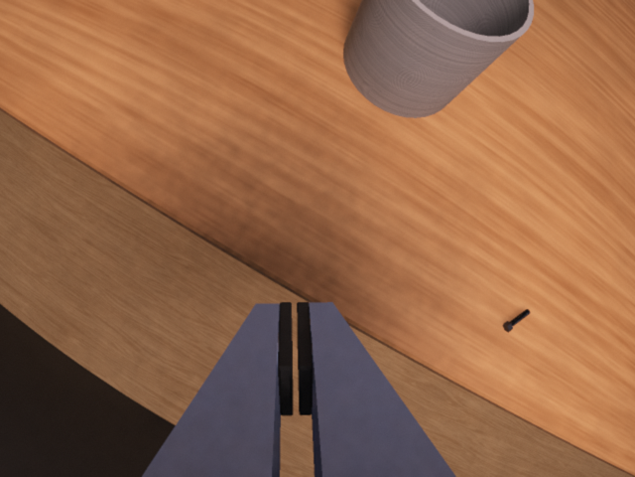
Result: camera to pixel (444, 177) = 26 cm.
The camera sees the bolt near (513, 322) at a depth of 25.2 cm.
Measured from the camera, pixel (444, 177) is 26 cm away.
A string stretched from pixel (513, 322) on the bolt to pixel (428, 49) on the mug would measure 17.3 cm.
